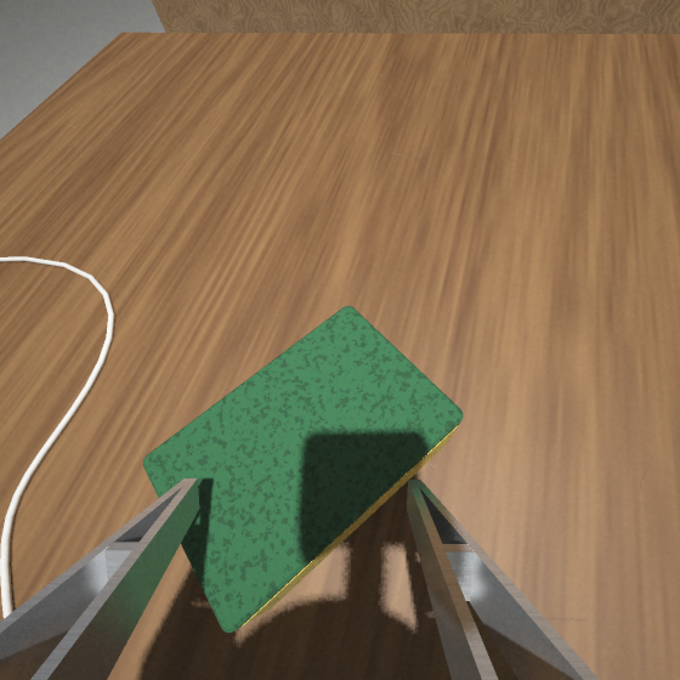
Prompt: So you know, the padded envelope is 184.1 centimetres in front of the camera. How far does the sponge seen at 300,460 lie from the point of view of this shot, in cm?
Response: about 12 cm

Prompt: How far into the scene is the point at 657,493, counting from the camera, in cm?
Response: about 13.6 cm

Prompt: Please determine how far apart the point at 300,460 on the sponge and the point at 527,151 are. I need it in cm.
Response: about 24 cm

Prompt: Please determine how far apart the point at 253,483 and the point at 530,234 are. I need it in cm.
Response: about 19 cm

